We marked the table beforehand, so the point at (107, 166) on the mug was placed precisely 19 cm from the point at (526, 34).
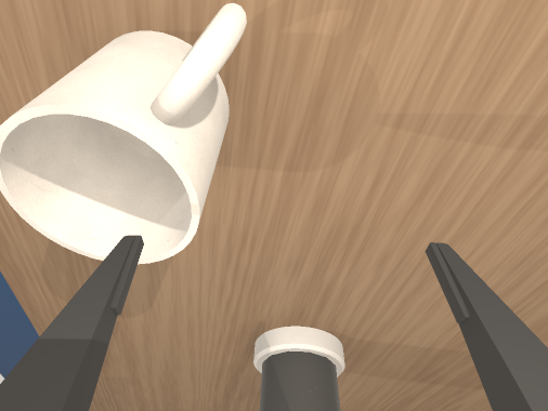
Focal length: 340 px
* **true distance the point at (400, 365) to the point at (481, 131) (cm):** 25.8
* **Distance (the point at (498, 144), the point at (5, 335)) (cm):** 257.4
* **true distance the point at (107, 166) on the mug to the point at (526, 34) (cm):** 19
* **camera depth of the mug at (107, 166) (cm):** 16
